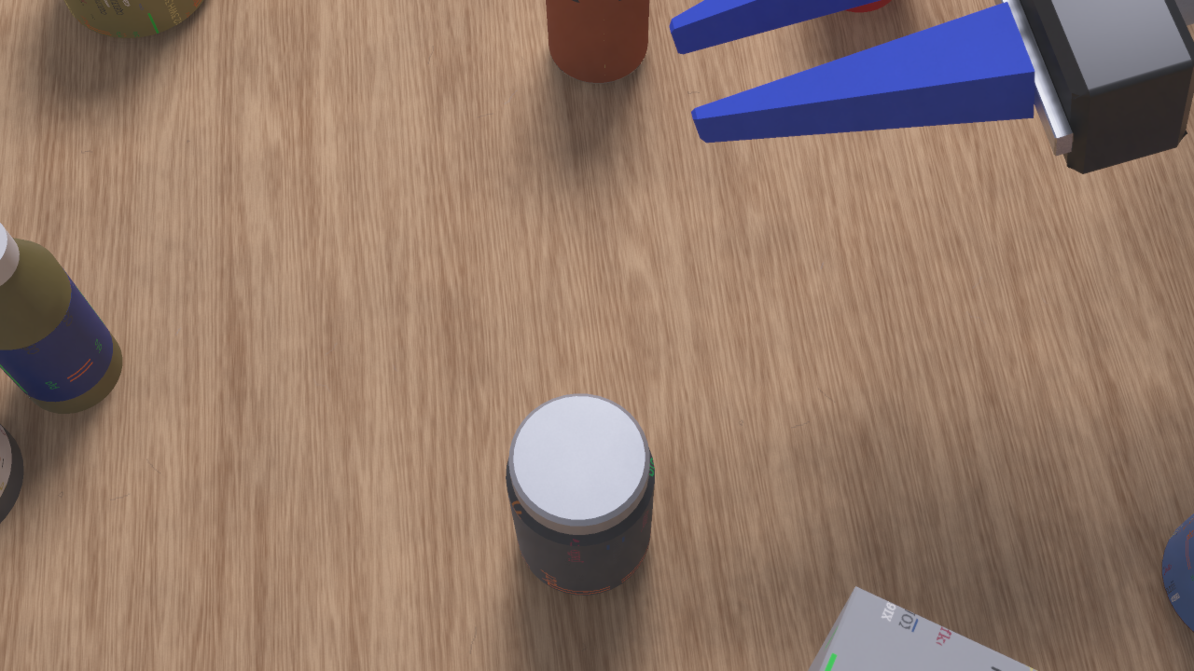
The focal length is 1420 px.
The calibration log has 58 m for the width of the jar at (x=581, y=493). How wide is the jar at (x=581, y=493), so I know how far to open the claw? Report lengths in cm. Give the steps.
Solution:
58 m can't be right, so I'll go by the picture.
Distance ≈ 56.6 cm
Edge pixels: (508, 494), (653, 494)
Size in pixels = 653 − 508 = 145 px
Actual size = distance × size in pixels ÷ focal length = 56.6 × 145 ÷ 1420 = 5.8 cm
